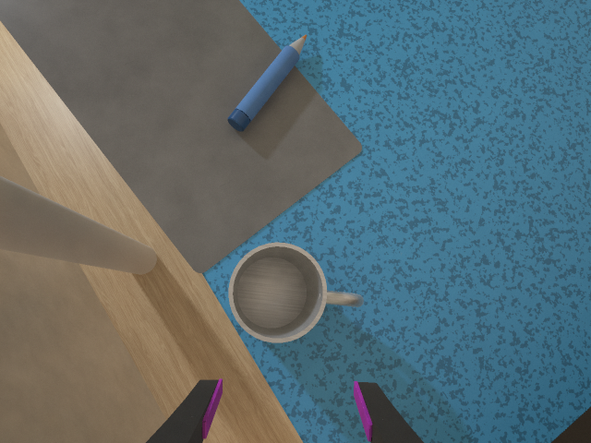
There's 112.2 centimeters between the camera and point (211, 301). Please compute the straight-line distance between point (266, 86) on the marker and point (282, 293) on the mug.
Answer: 19.7 centimeters.
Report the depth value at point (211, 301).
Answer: 112.2 centimeters.
